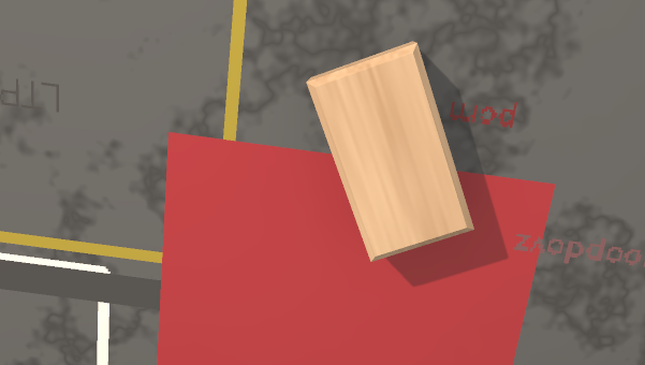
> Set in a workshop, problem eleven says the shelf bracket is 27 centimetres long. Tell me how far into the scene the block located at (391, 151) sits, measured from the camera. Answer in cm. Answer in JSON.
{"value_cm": 11.2}
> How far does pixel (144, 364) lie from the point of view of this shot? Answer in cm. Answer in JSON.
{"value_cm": 14.1}
